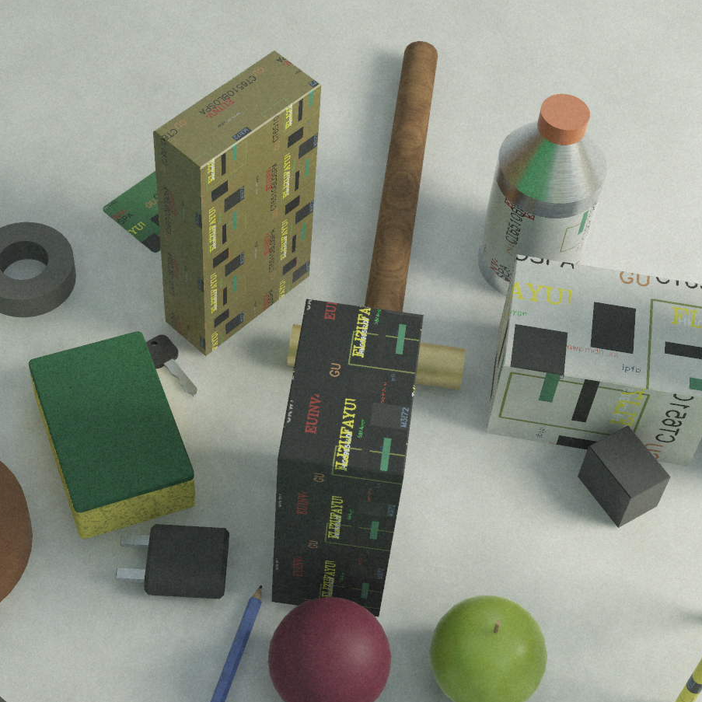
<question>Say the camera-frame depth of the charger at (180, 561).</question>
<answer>86.8 centimeters</answer>
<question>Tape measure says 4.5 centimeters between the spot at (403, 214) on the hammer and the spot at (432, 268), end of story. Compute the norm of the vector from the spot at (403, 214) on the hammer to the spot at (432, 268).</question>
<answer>4.5 centimeters</answer>
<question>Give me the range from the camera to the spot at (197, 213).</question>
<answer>92.5 centimeters</answer>
